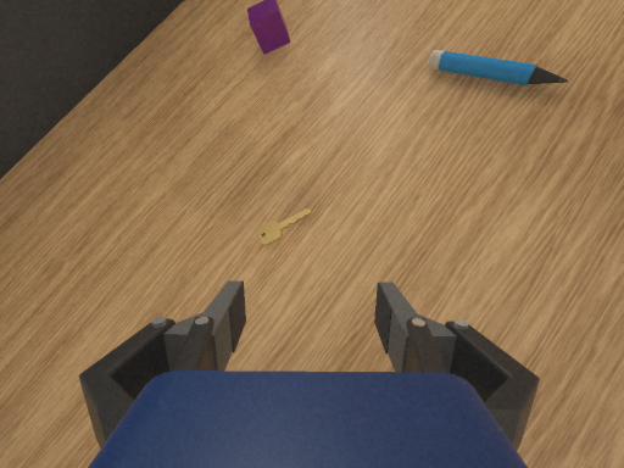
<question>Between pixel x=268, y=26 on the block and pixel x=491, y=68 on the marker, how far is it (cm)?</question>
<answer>24.4 centimeters</answer>
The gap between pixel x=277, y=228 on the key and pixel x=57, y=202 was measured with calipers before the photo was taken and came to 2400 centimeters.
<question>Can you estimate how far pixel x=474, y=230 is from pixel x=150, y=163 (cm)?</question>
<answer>34.6 centimeters</answer>
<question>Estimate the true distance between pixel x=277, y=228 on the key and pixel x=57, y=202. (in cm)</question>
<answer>Roughly 32.4 centimeters. The 2400 centimeters figure must have the wrong number or unit.</answer>
